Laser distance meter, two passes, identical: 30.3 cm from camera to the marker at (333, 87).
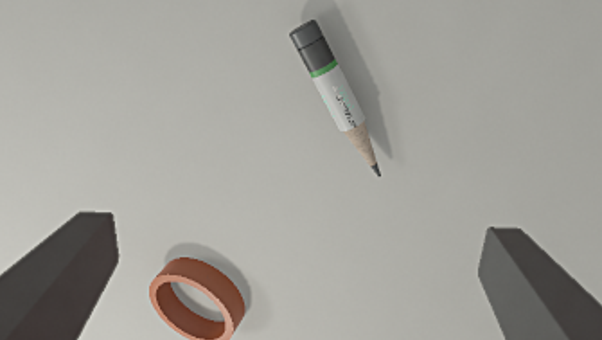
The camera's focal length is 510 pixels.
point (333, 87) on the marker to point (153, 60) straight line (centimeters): 14.3
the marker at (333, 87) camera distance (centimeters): 30.3
